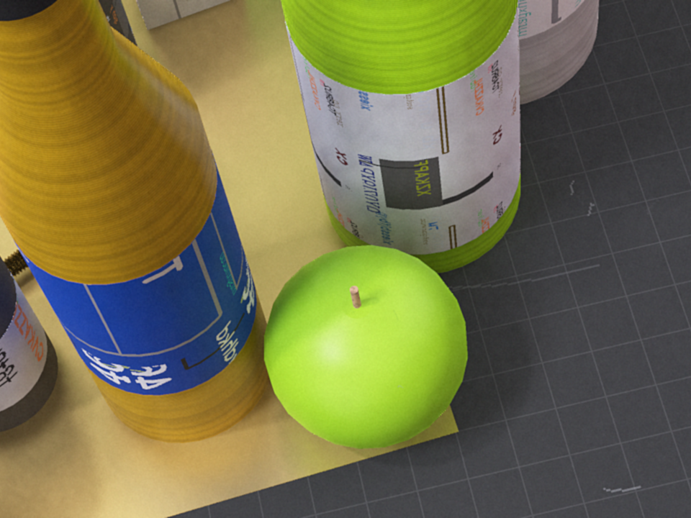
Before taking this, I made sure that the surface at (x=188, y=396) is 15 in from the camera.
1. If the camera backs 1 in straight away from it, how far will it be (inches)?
16
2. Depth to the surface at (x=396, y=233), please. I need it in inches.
15.8
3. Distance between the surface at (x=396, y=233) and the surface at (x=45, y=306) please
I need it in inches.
3.7
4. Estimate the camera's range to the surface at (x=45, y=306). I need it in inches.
16.7
